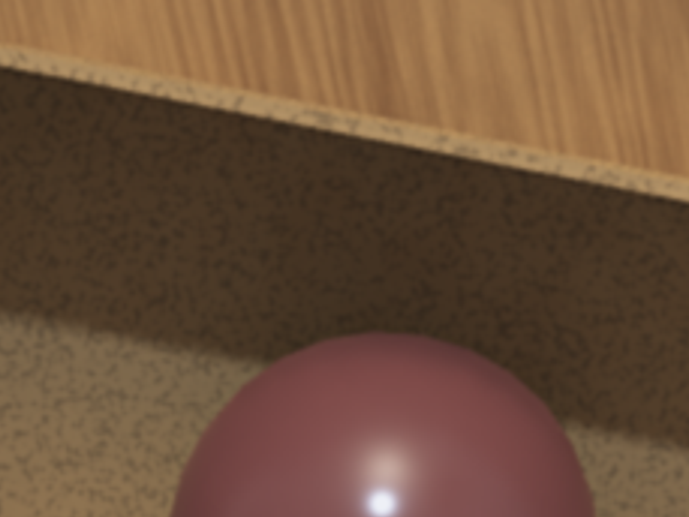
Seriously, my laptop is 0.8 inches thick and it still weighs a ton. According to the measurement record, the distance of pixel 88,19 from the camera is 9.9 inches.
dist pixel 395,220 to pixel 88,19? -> Straight-line distance, pixel 395,220 to pixel 88,19: 2.6 inches.
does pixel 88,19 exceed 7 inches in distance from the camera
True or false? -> True.
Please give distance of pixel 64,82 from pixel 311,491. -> The 3D distance between pixel 64,82 and pixel 311,491 comes to 3.9 inches.
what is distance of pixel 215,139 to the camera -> Relative to the camera, pixel 215,139 sits at a depth of 9.8 inches.
